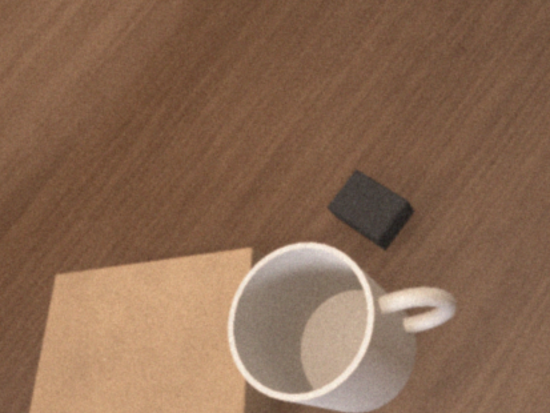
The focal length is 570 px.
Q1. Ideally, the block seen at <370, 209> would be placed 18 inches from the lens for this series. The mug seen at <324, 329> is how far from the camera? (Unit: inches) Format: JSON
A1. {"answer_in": 15.6}

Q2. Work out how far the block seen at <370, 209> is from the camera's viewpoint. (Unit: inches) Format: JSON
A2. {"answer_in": 15.6}

